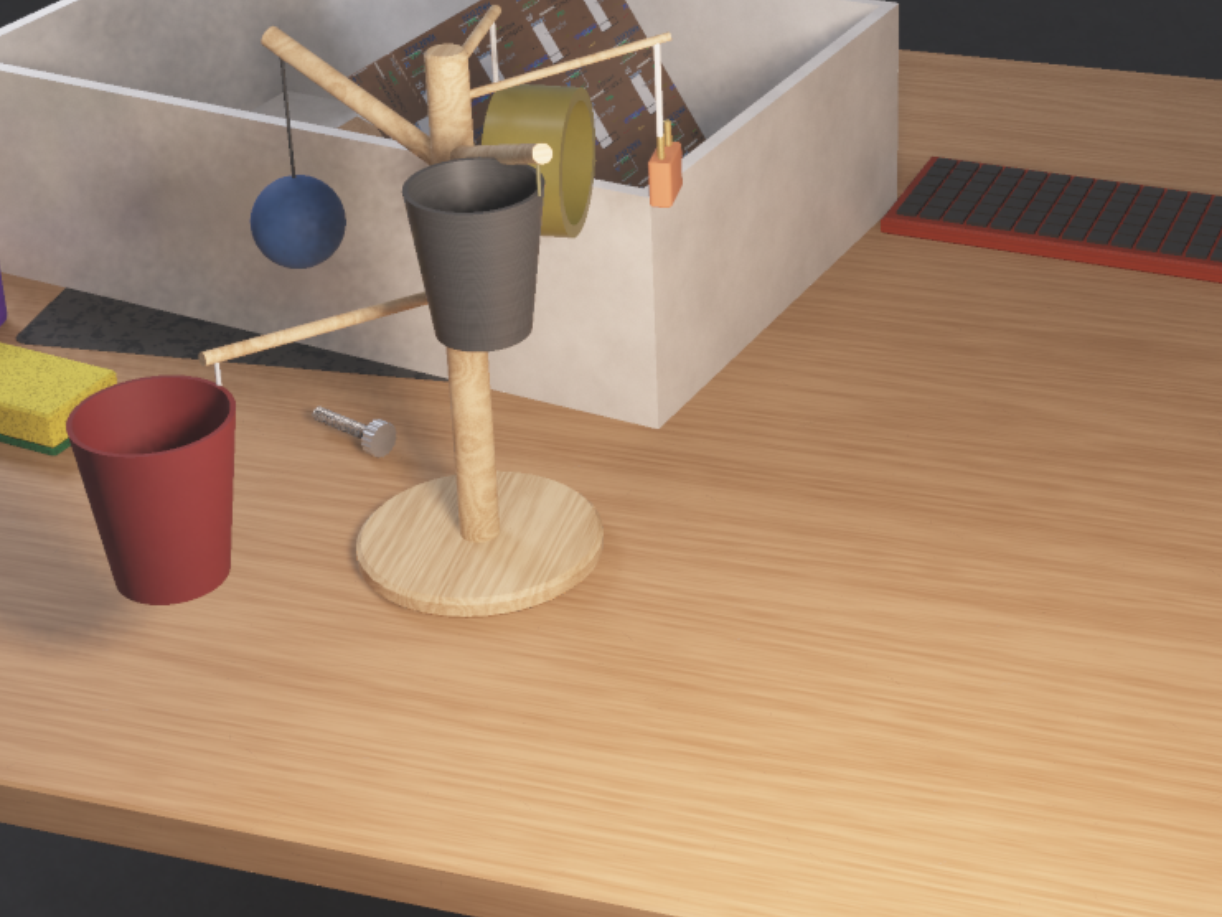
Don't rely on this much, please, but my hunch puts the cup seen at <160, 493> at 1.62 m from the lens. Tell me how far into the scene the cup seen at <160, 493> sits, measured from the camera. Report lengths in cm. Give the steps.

Real span ~ 12.3 cm
Edges: (150, 376), (150, 604)
Span in pixels = 604 - 376 = 228 px
Focal length ~ 2470 px
Depth = focal length * real span / span in pixels = 2470 * 12.3 / 228 = 133.2 cm
